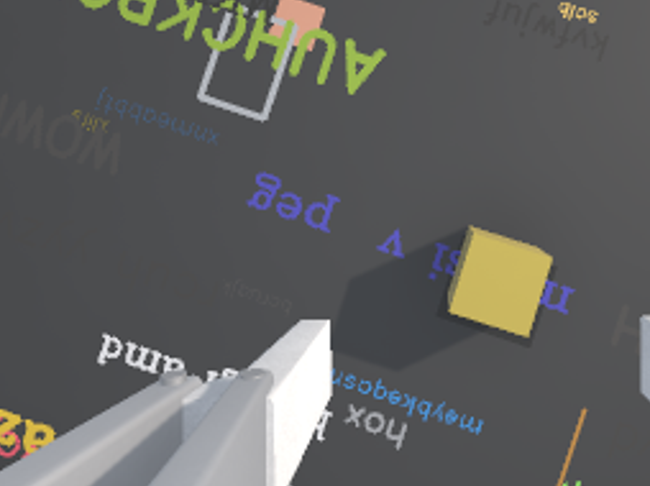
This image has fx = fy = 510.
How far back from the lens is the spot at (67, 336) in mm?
The spot at (67, 336) is at a depth of 301 millimeters.

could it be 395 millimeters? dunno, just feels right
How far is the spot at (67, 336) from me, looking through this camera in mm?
The camera sees the spot at (67, 336) at a depth of 301 millimeters.

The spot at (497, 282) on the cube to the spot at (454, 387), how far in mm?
The spot at (497, 282) on the cube and the spot at (454, 387) are 72 millimeters apart.

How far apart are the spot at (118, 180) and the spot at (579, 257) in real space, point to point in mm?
The distance from the spot at (118, 180) to the spot at (579, 257) is 236 millimeters.

